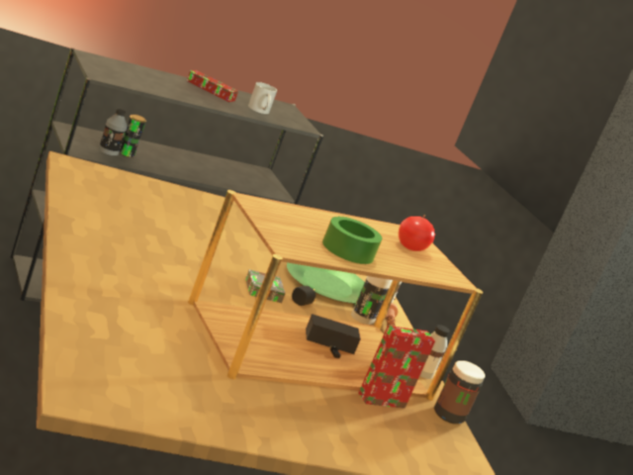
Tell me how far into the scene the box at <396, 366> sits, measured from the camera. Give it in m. Close to 2.17 m.
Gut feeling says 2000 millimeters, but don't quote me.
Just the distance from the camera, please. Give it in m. Approximately 2.17 m.
